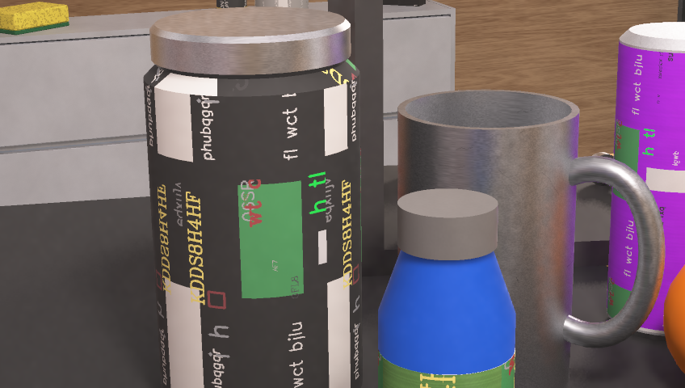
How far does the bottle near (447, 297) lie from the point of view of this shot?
15 in
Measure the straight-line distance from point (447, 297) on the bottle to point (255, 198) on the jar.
4.3 in
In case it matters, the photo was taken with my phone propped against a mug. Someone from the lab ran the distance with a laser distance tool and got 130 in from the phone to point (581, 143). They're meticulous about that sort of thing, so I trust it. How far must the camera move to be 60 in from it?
70 in
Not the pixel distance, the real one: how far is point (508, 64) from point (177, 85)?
108.7 in
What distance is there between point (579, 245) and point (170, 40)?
11.4 in
